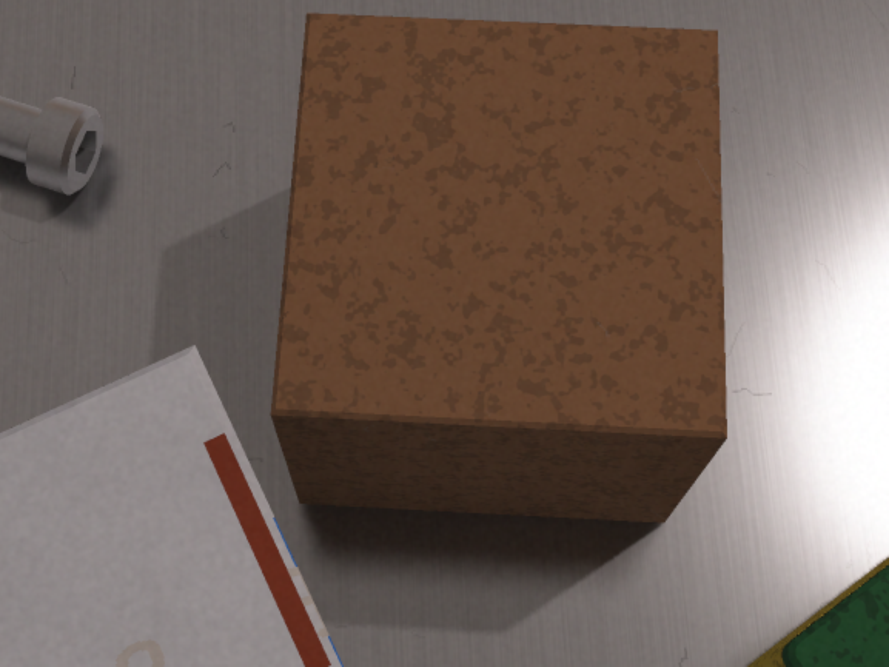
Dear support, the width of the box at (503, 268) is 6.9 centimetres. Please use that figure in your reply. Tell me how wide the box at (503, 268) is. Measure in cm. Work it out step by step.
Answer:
True size = 6.9 cm, as given
So the width is 6.9 cm.
